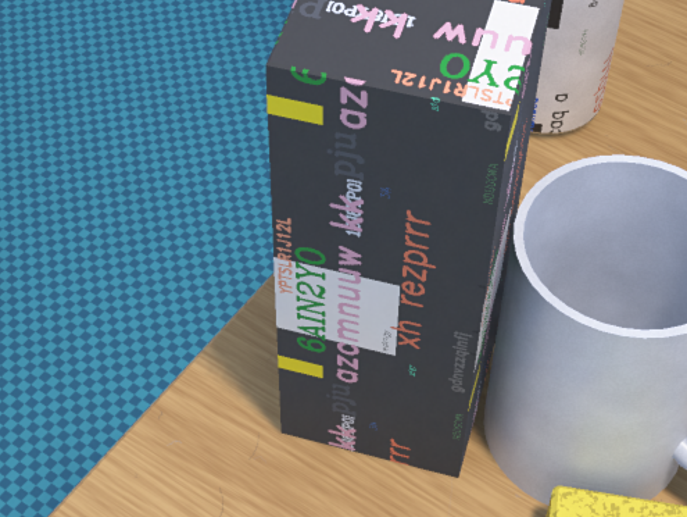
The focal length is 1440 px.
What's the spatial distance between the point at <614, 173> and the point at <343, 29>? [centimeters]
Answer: 12.8 centimetres
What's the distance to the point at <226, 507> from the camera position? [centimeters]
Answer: 51.5 centimetres
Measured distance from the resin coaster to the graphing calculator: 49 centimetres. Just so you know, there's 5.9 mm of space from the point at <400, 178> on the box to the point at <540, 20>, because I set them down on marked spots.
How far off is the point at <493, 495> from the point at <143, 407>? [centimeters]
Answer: 89.2 centimetres
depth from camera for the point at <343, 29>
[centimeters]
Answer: 39.5 centimetres
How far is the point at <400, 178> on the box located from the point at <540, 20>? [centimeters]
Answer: About 5.9 centimetres, going by the photo. Is 5.9 mm a typo?
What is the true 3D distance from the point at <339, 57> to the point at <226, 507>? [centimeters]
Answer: 19.6 centimetres
